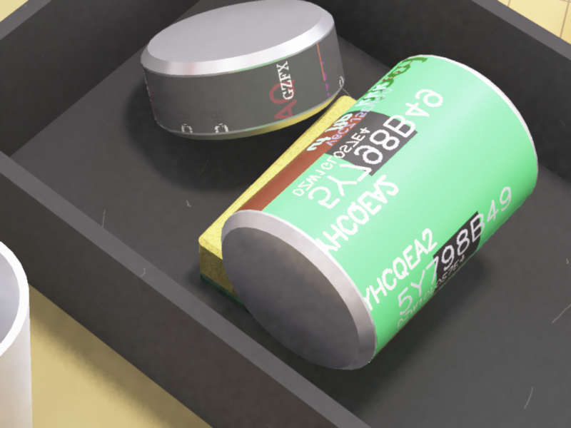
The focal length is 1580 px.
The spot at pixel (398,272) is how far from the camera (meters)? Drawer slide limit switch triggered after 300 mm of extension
0.561 m
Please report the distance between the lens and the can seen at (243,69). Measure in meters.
0.644 m
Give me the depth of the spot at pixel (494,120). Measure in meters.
0.591 m
